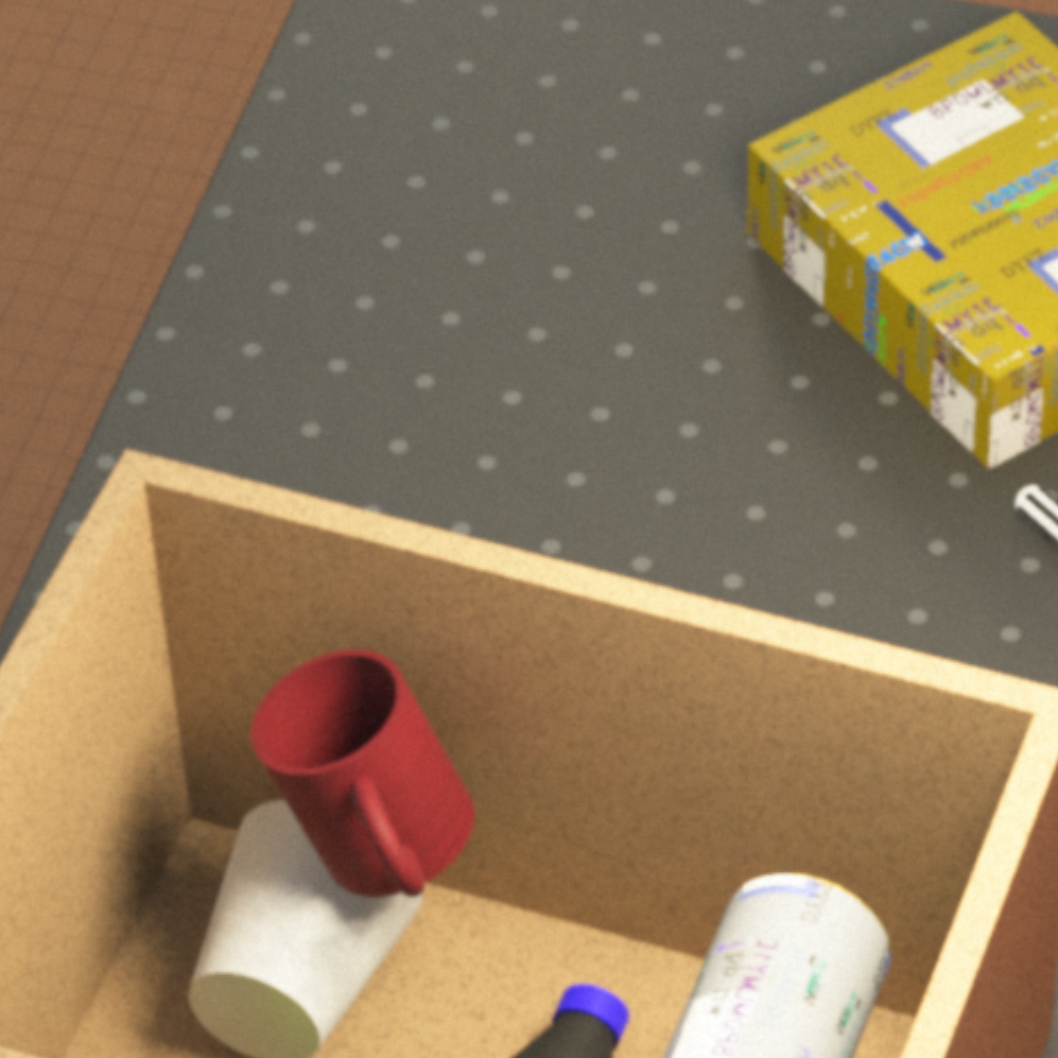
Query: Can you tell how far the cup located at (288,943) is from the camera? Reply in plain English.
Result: The distance between the lens and the cup located at (288,943) is 1.9 metres.
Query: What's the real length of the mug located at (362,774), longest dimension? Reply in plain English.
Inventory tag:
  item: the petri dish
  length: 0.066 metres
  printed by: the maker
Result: The overall length of the mug located at (362,774) works out to 0.1 metres.
